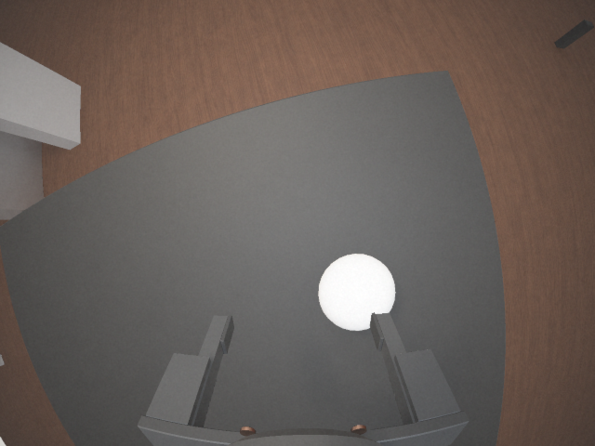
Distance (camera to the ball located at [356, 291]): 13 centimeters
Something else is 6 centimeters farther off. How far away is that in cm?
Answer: 19 centimeters
